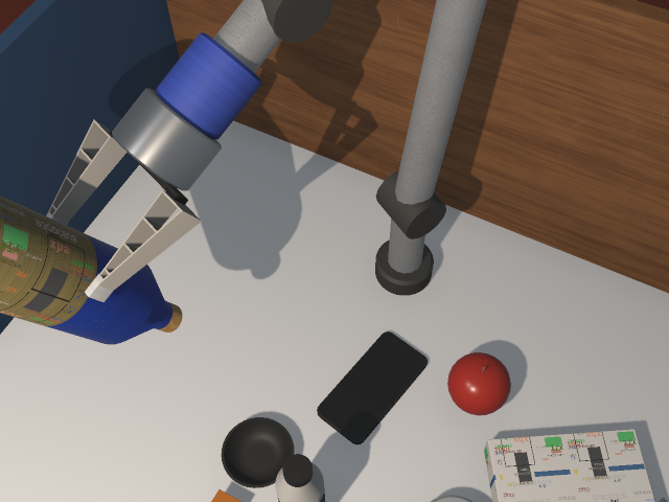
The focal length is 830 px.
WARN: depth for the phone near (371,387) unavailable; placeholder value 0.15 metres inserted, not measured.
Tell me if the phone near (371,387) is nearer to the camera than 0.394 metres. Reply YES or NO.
NO
